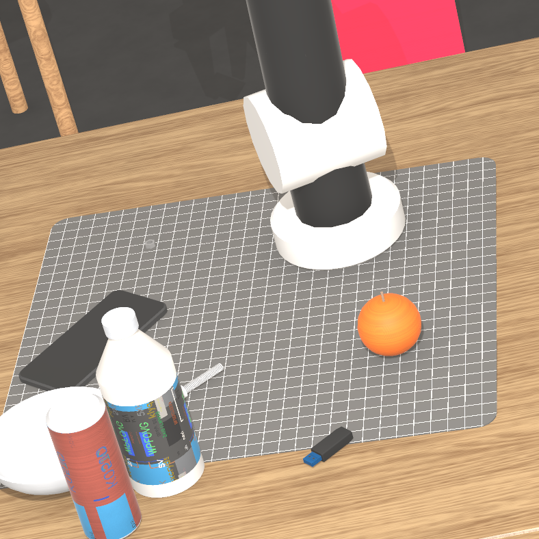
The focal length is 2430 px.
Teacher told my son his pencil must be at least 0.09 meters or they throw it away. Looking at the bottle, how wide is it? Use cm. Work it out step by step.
Depth: about 213.3 cm
Opposite edges: (108, 413), (181, 390)
Span in the image = sqrt((181 - 108)^2 + (413 - 390)^2) = 77 px
Real span = depth * span in the image / focal length = 213.3 * 77 / 2430 = 6.8 cm
